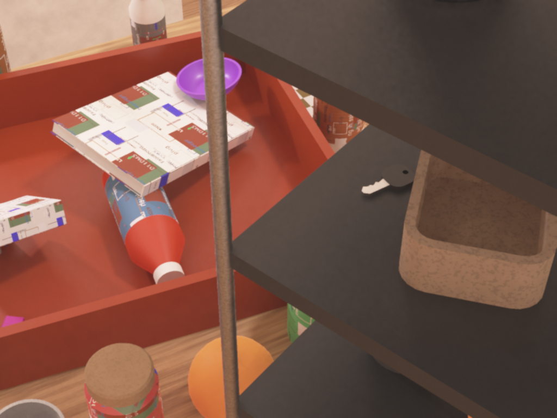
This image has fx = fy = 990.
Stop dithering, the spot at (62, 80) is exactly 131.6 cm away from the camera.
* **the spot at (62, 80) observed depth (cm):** 131.6
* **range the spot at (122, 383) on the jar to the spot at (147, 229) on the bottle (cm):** 28.9
